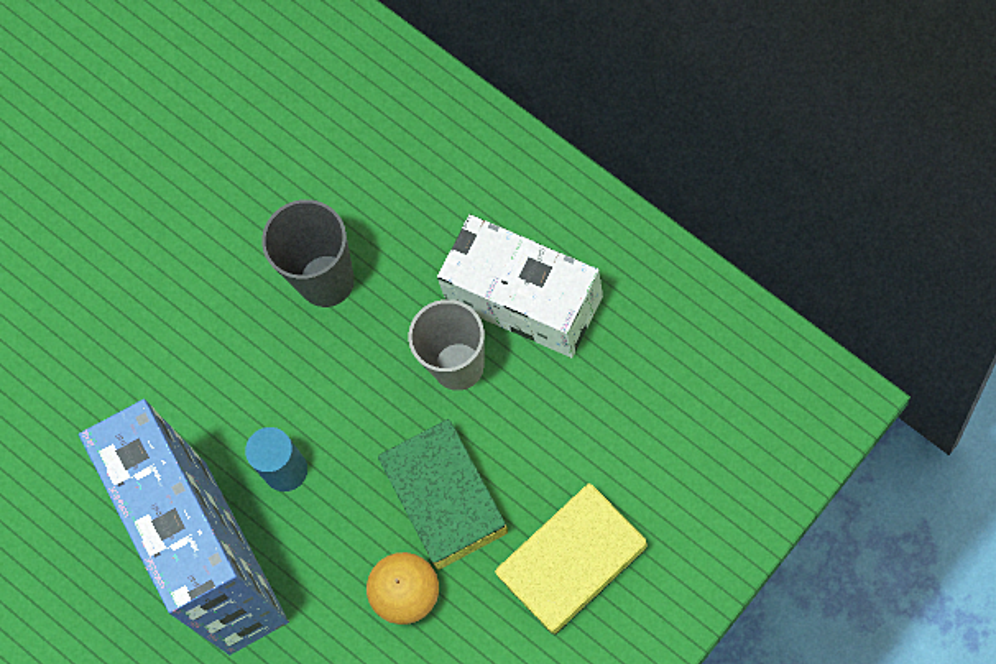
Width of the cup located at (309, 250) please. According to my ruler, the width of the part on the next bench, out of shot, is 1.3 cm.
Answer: 10 cm
